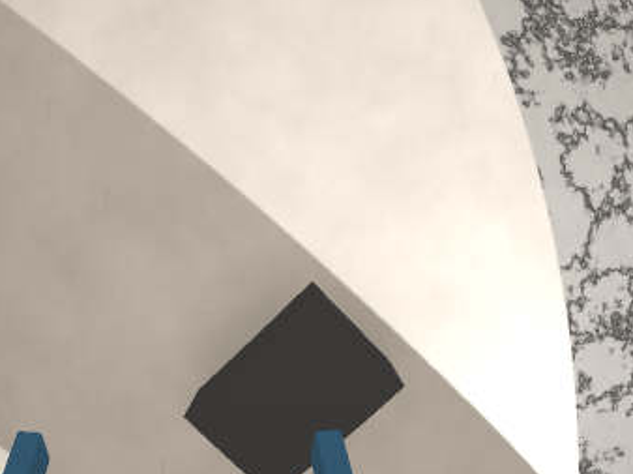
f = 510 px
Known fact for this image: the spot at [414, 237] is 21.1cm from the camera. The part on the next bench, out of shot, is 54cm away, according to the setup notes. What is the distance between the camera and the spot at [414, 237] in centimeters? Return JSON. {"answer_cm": 21.1}
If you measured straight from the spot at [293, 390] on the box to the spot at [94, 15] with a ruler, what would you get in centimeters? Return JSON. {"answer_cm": 18.3}
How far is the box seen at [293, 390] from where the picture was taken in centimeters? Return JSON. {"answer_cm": 18}
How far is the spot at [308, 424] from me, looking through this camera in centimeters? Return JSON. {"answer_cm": 18.1}
